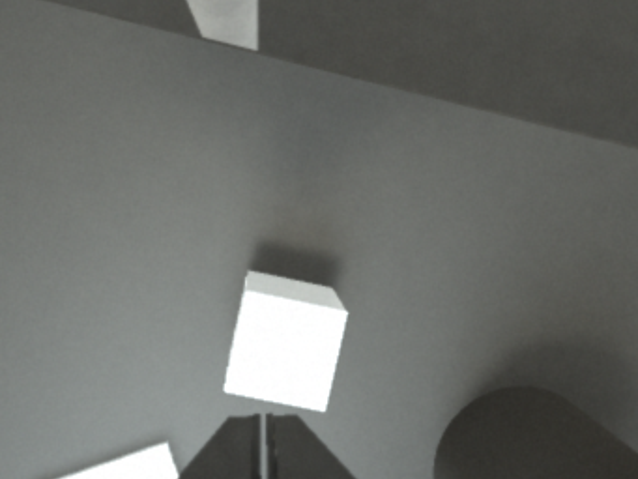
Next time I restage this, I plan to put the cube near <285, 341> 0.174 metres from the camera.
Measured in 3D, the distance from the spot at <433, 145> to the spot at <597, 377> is 0.142 metres.
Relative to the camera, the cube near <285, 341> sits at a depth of 0.215 metres.
